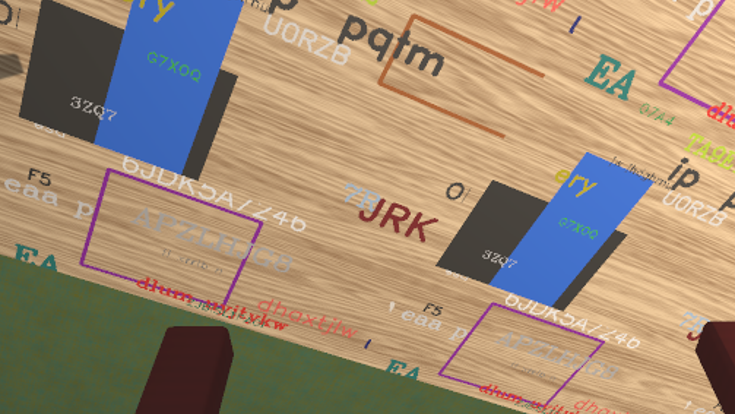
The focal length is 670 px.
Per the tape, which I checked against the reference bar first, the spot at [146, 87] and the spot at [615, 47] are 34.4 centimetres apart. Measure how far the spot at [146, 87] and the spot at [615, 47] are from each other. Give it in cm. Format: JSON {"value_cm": 34.4}
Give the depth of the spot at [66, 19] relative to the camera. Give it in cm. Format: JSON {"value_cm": 47.1}
